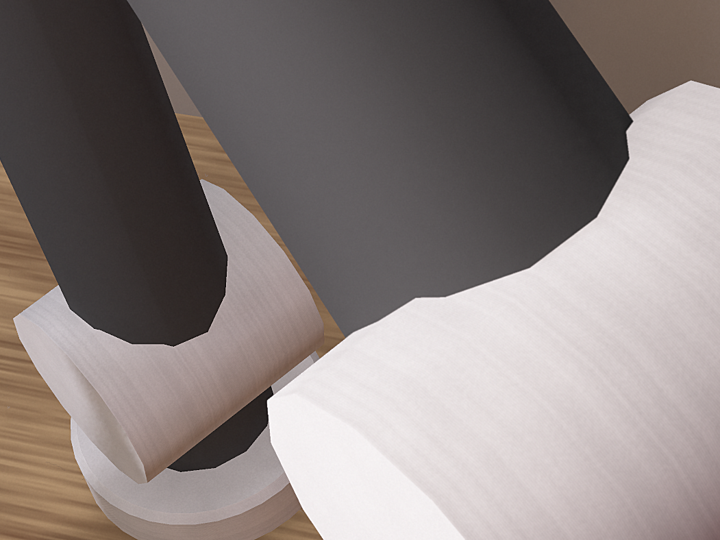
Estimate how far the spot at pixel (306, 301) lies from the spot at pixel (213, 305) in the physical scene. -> Around 48 millimeters.
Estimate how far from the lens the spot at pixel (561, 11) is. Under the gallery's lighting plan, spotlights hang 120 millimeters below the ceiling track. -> Around 1105 millimeters.
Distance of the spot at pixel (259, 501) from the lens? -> Around 1080 millimeters.
